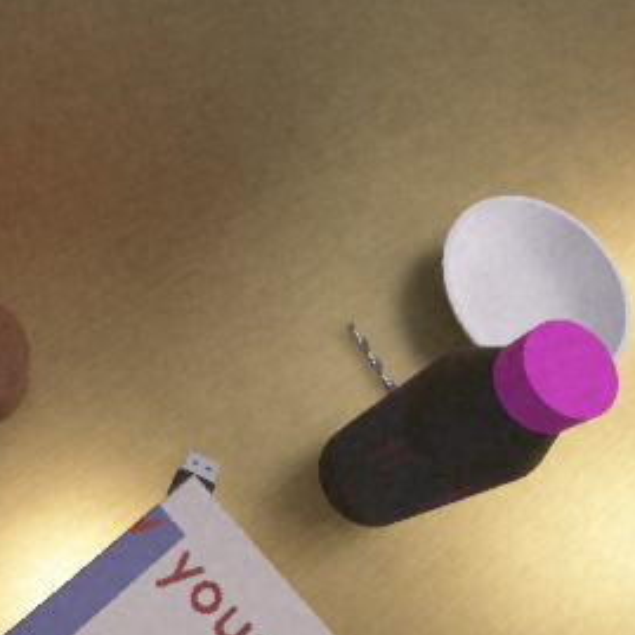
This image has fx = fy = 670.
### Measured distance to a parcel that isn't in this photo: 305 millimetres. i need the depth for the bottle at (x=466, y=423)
214 millimetres

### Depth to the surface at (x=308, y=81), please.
396 millimetres

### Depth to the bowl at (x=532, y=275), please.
387 millimetres

